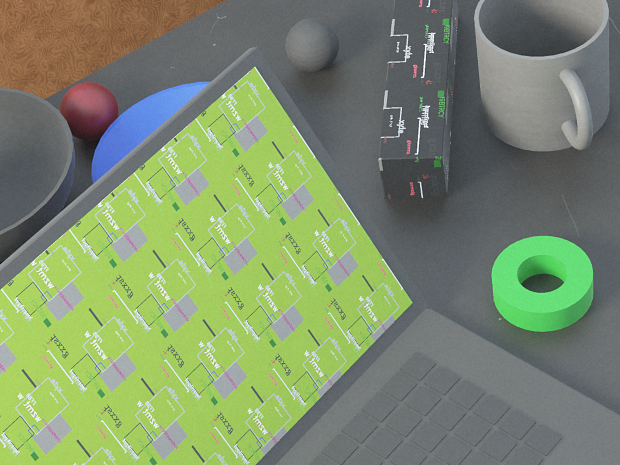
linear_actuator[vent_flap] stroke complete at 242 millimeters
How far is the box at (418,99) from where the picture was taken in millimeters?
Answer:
1164 mm.
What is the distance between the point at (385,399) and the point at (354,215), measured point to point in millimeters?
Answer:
115 mm.
